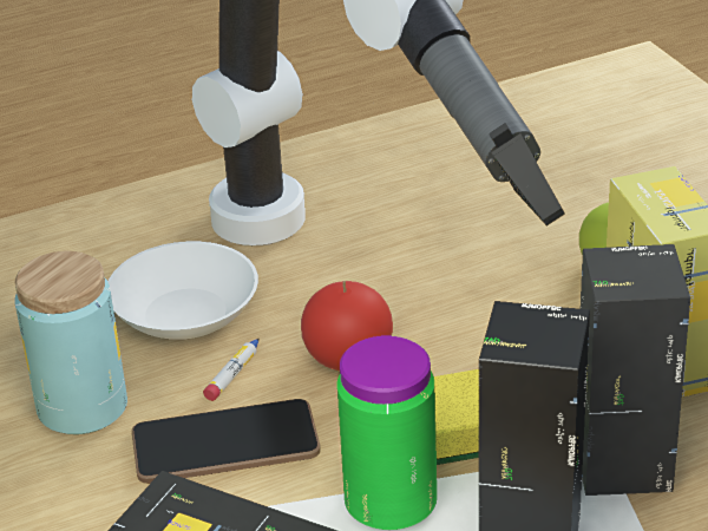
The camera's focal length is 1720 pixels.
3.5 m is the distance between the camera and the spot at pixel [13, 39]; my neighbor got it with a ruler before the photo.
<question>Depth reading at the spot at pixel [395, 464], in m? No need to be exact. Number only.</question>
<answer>1.2</answer>
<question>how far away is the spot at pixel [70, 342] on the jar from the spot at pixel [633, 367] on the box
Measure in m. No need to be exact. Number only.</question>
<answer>0.4</answer>
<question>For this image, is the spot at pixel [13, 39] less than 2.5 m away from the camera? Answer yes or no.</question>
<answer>no</answer>
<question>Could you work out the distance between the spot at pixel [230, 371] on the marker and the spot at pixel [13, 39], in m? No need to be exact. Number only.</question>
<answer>2.3</answer>
